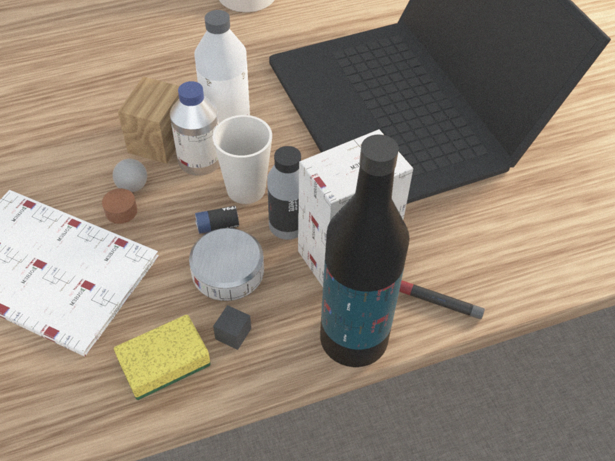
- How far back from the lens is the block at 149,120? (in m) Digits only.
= 0.933
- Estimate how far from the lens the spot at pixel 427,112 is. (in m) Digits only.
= 1.04
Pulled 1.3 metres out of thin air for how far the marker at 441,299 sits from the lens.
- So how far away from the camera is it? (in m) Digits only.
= 0.853
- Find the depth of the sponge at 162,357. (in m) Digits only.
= 0.784
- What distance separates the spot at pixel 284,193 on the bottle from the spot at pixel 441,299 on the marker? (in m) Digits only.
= 0.215
